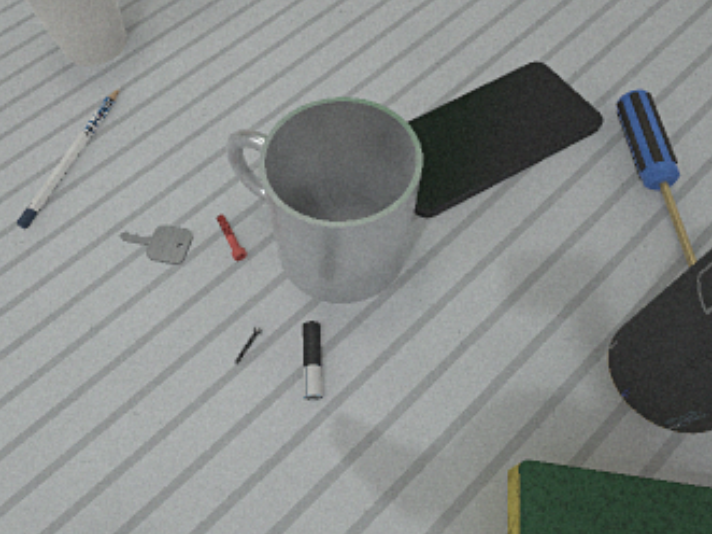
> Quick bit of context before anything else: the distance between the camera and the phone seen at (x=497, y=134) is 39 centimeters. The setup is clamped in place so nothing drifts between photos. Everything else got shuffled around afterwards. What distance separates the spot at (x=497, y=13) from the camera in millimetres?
The range from the camera to the spot at (x=497, y=13) is 459 mm.
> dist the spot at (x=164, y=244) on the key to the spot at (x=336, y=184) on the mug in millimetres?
In the real scene, the spot at (x=164, y=244) on the key and the spot at (x=336, y=184) on the mug are separated by 119 mm, point to point.
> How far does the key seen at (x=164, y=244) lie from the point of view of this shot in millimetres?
Measured from the camera, the key seen at (x=164, y=244) is 353 mm away.
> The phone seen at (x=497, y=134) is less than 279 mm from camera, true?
Nope.
